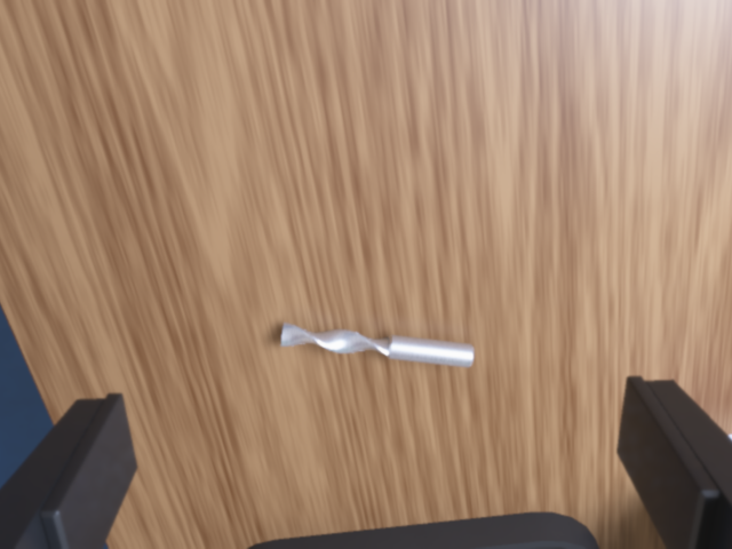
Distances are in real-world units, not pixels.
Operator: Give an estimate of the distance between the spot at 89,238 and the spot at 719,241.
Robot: approximately 11 inches
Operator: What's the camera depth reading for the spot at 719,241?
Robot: approximately 12.6 inches
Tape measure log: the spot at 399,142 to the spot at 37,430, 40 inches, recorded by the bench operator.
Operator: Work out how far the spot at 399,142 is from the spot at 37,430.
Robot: 40 inches
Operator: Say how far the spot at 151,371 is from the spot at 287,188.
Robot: approximately 4.5 inches
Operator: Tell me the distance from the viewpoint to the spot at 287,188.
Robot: approximately 11.8 inches
